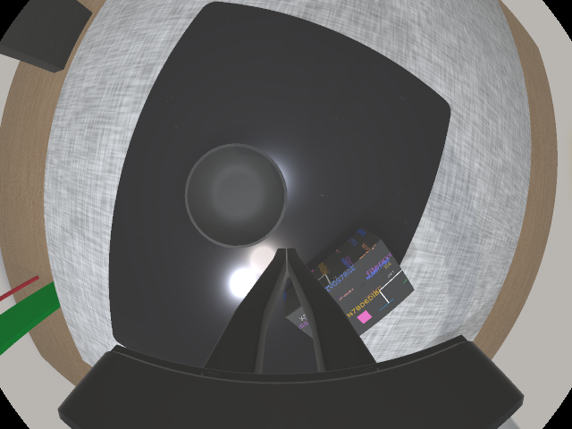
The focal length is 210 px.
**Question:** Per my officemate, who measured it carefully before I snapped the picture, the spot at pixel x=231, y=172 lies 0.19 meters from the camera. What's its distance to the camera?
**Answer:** 0.19 meters.

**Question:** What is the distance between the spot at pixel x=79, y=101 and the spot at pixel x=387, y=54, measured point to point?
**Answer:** 0.42 meters.

